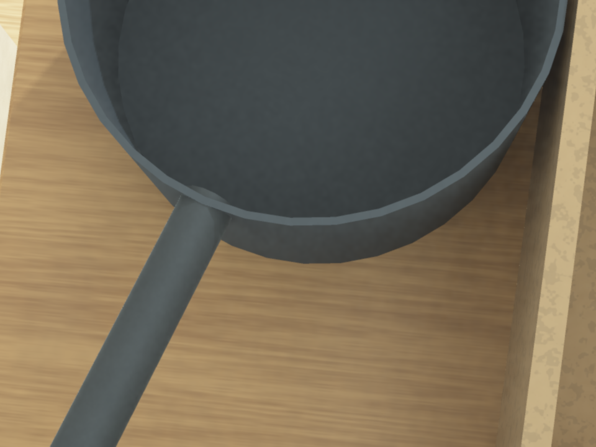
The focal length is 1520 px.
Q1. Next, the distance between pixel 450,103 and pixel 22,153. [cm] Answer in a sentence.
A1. The 3D distance between pixel 450,103 and pixel 22,153 comes to 19.9 centimeters.

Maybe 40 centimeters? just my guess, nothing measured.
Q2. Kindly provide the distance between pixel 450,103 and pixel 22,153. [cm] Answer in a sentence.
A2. As the crow flies, pixel 450,103 to pixel 22,153 is 19.9 centimeters.

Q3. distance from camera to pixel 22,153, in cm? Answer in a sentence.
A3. The scene depth at pixel 22,153 is 70.3 centimeters.

